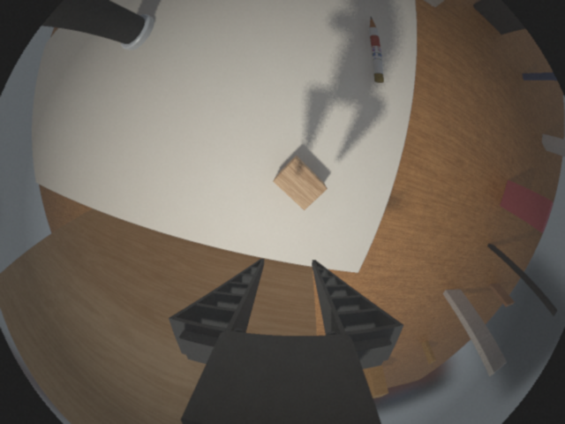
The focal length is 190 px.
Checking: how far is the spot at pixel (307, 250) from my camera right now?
35.3 cm
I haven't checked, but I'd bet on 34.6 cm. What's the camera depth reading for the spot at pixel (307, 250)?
35.3 cm
